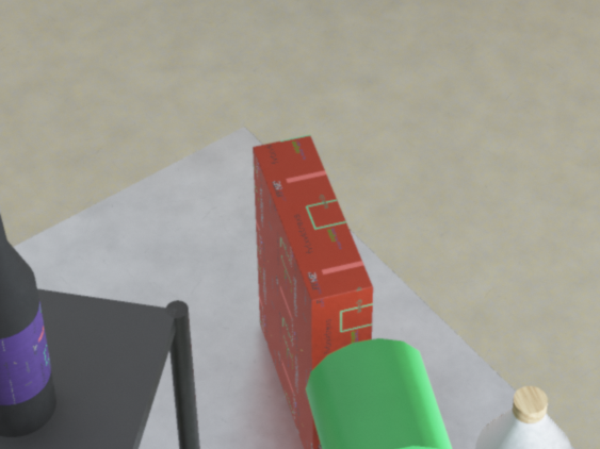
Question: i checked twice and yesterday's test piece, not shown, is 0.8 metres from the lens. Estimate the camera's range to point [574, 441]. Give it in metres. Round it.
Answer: 2.9

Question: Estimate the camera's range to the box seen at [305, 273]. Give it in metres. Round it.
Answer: 1.8

